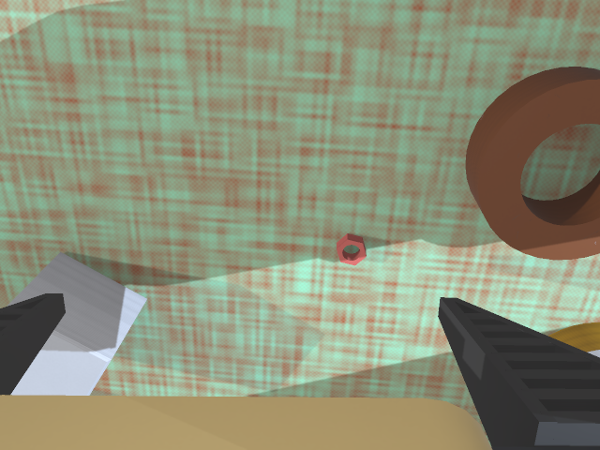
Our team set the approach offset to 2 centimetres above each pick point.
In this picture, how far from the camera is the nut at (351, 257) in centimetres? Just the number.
19
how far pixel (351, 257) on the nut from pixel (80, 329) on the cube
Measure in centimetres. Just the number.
9.8
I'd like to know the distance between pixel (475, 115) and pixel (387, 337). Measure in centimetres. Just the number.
9.2
